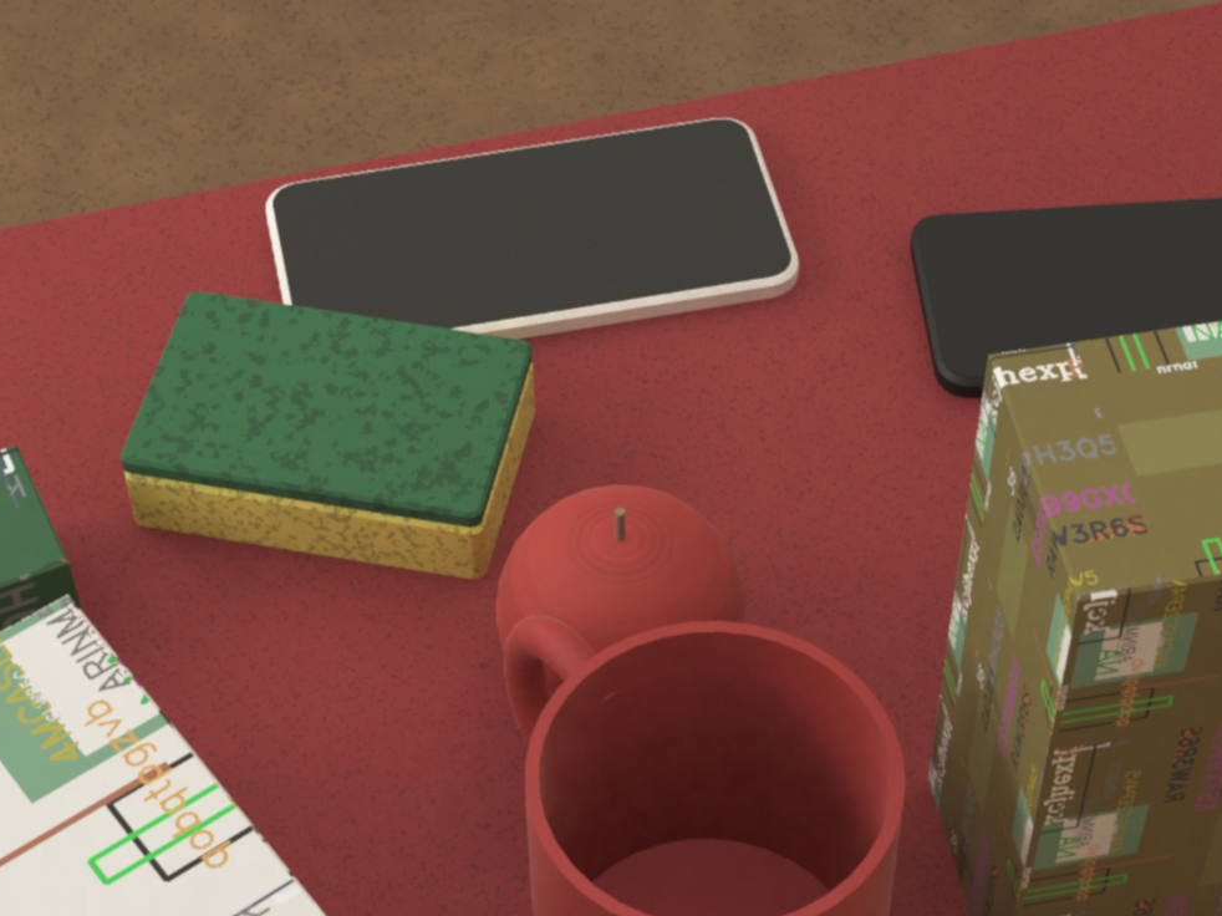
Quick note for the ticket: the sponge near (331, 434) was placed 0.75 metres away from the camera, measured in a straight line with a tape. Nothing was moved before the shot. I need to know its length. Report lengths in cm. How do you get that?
Distance ≈ 75.0 cm, as given
Edges: (142, 402), (517, 462)
Apparent size = √((517 - 142)² + (462 - 402)²) = 380 px
Focal length ≈ 2790 px
Actual size = distance · apparent size / focal length = 75.0 · 380 / 2790 = 10.2 cm
